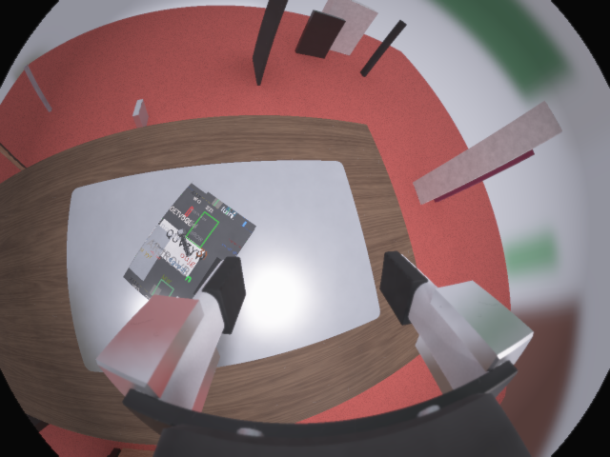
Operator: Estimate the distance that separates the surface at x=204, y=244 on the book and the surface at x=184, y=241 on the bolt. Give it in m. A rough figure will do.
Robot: 0.03
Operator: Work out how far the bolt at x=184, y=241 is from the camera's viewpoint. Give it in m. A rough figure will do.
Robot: 0.27
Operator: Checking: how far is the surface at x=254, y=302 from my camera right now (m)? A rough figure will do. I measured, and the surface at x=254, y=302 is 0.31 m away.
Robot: 0.31
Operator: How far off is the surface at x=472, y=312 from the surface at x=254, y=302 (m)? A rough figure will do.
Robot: 0.31
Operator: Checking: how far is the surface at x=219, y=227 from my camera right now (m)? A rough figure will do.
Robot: 0.3
